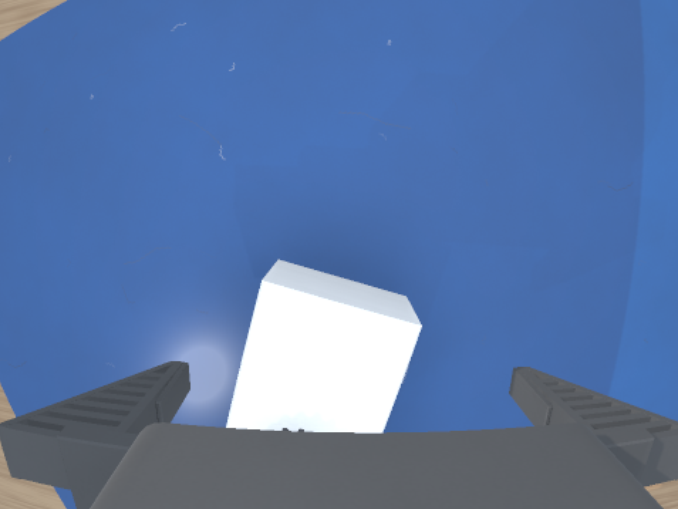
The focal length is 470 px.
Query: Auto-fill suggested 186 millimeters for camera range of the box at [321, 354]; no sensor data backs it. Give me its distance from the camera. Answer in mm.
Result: around 153 millimeters
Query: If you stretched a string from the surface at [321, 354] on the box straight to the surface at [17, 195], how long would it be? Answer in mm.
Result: around 161 millimeters
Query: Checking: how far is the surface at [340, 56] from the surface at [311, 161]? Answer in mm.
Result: around 44 millimeters
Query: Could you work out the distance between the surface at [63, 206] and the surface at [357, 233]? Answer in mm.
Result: around 132 millimeters
